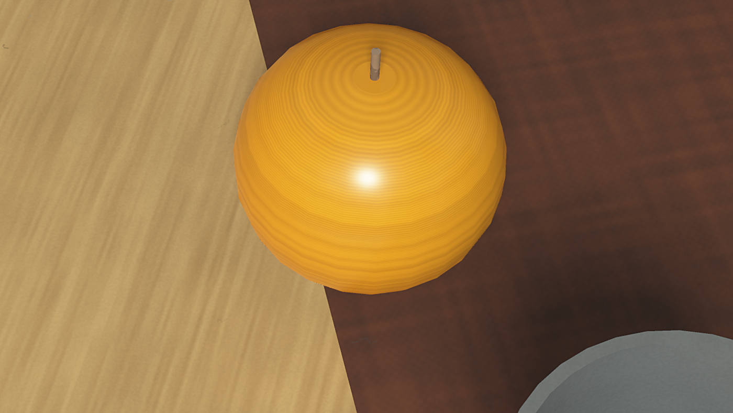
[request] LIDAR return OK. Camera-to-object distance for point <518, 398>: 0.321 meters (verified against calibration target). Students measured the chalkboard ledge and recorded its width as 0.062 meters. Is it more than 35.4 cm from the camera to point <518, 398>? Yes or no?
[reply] No.
